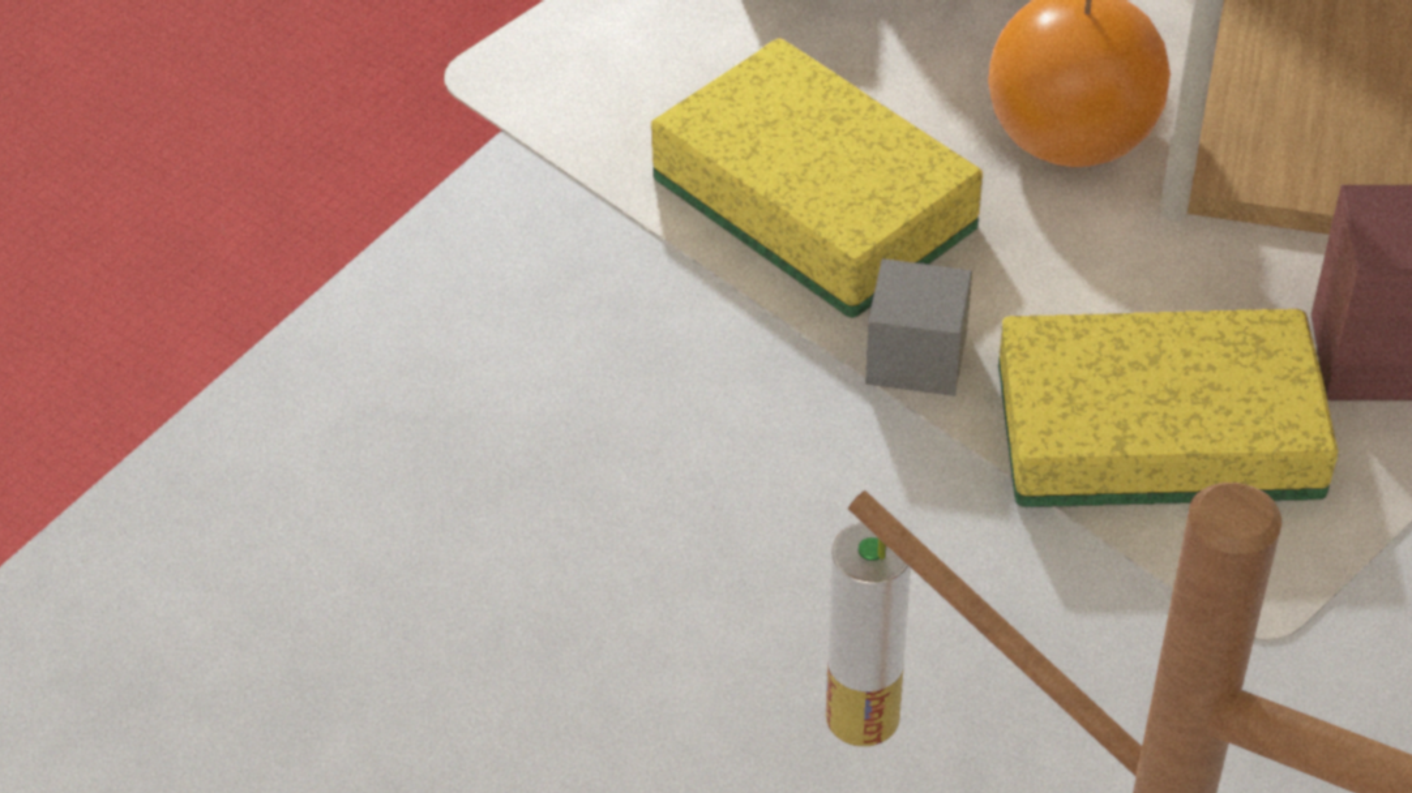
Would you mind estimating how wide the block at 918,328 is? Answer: 3.5 centimeters.
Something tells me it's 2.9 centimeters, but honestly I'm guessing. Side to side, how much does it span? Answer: 3.5 centimeters.
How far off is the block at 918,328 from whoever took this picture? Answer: 95.5 centimeters.
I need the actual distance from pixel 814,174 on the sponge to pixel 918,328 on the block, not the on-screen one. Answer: 9.1 centimeters.
